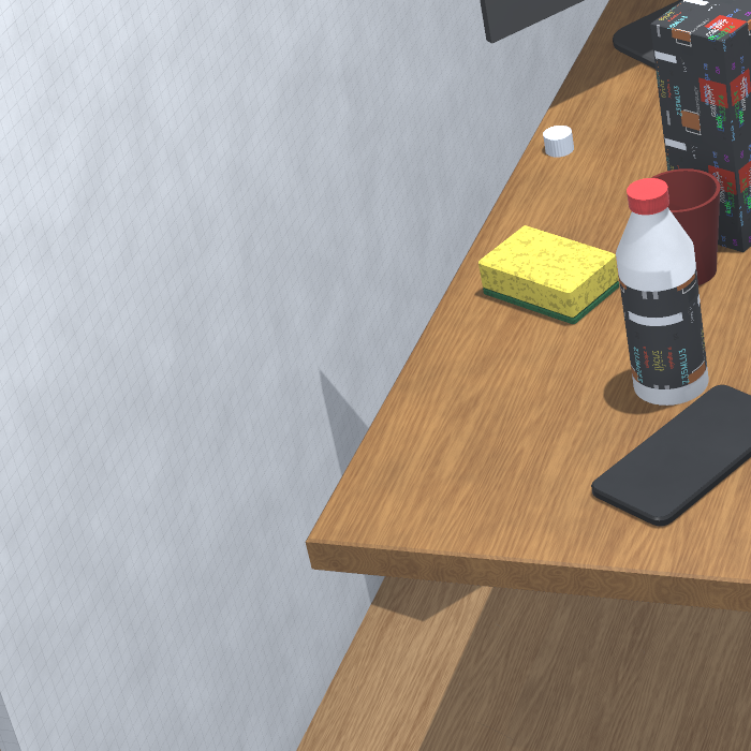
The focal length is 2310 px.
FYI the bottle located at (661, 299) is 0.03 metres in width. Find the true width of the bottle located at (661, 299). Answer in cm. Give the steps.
True size ≈ 3.0 cm (given)
Answer: 3.0 cm
